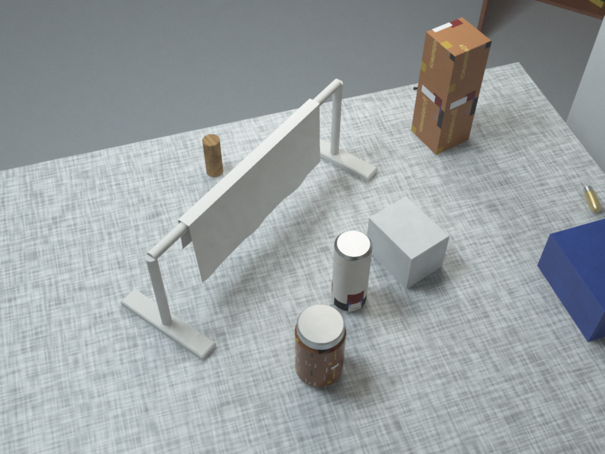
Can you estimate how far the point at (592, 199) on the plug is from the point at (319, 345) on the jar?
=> 572 mm
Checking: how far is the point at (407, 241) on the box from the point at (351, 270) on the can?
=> 119 mm
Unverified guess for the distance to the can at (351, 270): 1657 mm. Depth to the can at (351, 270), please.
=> 1060 mm
